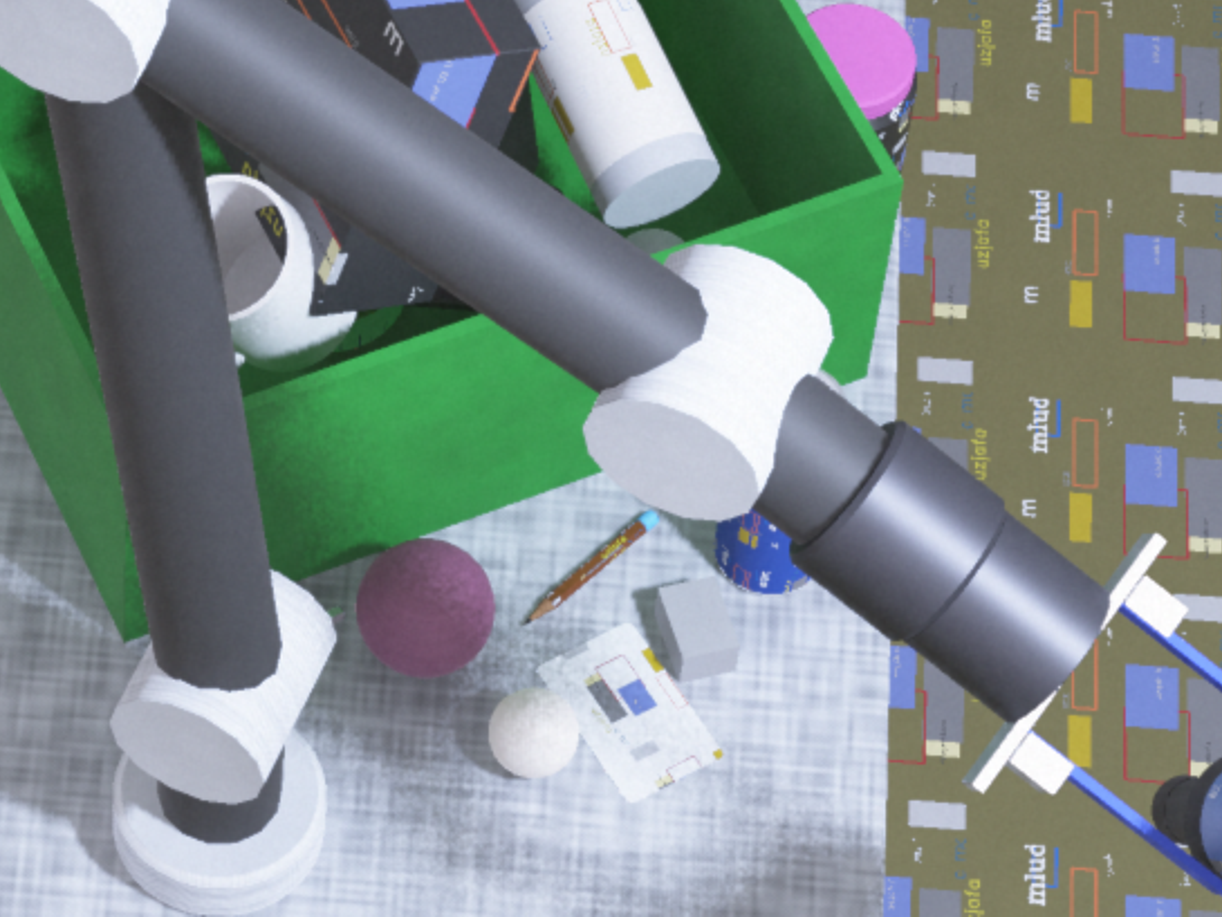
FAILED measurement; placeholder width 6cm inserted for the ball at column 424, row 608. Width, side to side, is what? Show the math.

Depth ≈ 292.0 cm
Opposite edges: (357, 607), (494, 607)
Size in the image = 494 − 357 = 137 px
Focal length ≈ 6160 px
Physical size = depth × size in the image / focal length = 292.0 × 137 / 6160 = 6.5 cm
